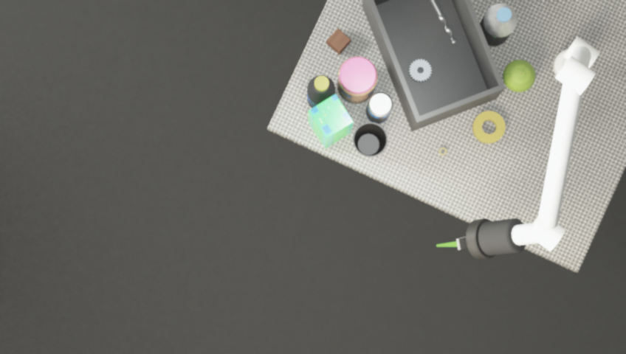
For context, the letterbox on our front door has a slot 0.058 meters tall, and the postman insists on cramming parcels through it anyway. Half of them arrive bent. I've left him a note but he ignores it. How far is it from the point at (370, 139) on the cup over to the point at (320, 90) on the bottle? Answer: 0.26 meters
